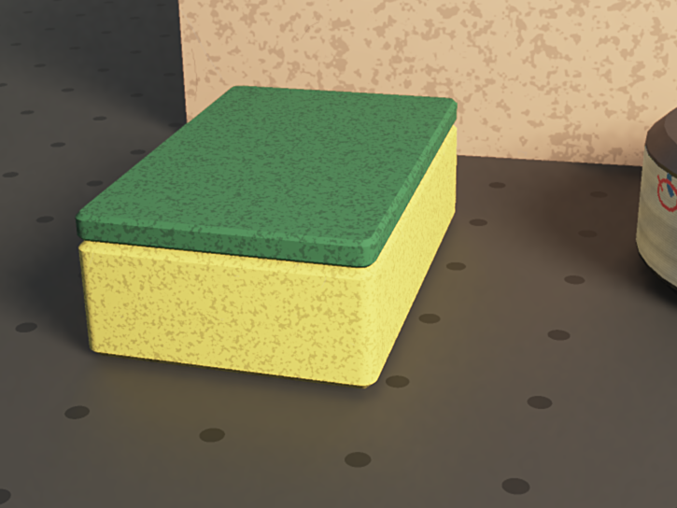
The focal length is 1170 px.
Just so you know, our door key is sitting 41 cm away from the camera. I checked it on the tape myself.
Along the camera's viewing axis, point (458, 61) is 35.6 cm out.
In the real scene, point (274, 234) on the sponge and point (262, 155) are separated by 4.6 cm, point to point.
